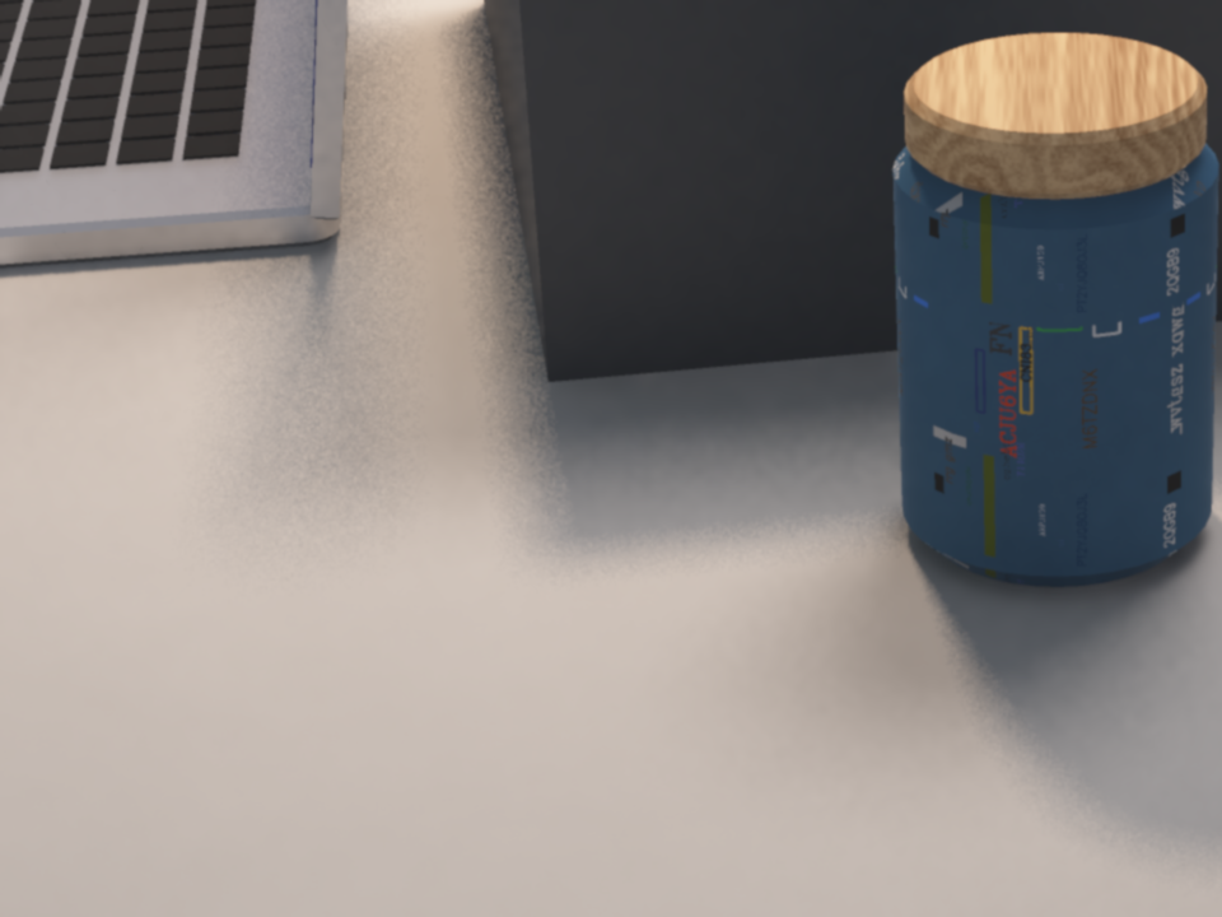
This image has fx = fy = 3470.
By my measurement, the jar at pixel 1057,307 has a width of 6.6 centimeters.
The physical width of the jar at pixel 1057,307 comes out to 6.6 centimeters.
